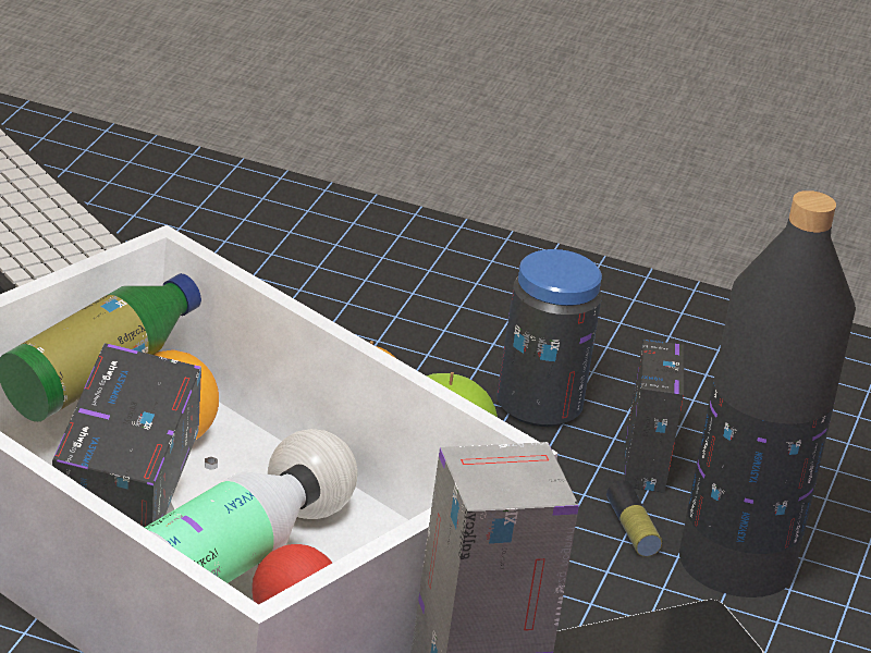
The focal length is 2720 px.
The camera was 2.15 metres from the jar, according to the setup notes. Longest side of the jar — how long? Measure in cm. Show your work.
Distance from the camera = 215.0 cm (as stated)
Edge pixels: (535, 424), (564, 250)
Size in the image = sqrt((564 - 535)**2 + (424 - 250)**2) = 176 px
Real size = distance from the camera * size in the image / focal length = 215.0 * 176 / 2720 = 13.9 cm
